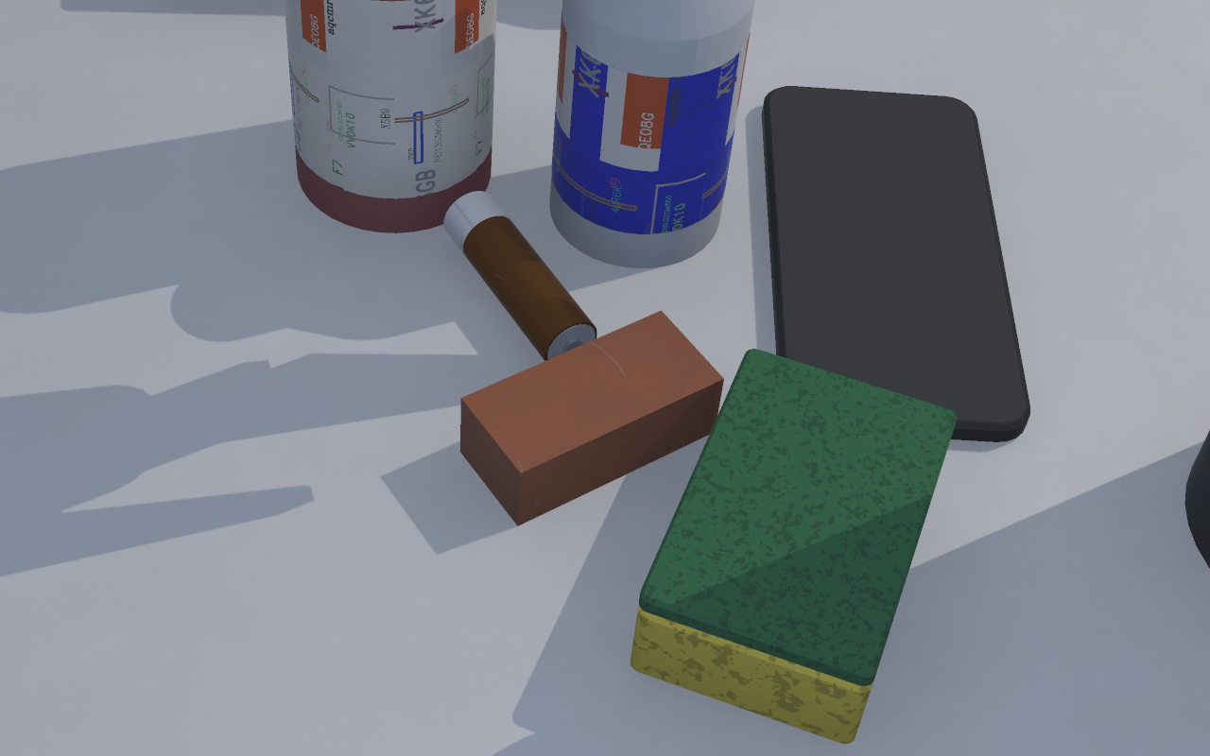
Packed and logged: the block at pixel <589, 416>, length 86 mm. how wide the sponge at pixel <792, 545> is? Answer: roughly 72 mm
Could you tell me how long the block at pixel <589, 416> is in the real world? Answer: 86 mm
